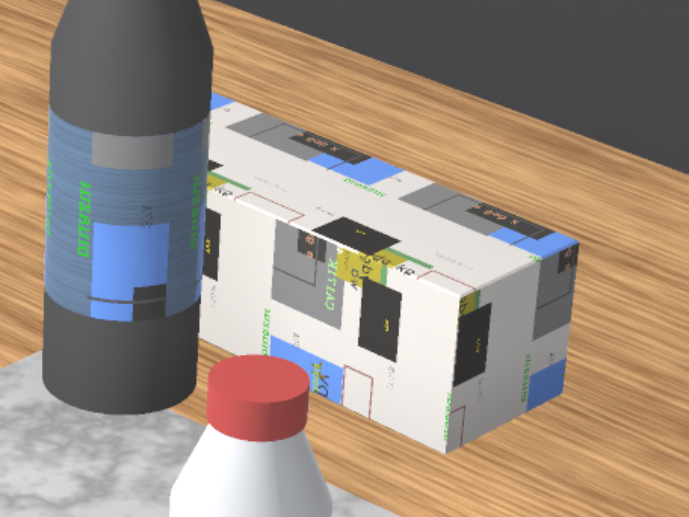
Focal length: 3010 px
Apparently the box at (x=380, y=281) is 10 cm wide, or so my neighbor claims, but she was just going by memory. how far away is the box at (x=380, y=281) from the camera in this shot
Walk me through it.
Actual span ~ 9.7 cm
Edges: (324, 396), (414, 174)
Span in pixels = sqrt((414 - 324)**2 + (396 - 174)**2) = 240 px
Distance = focal length * actual span / span in pixels = 3010 * 9.7 / 240 = 121.7 cm
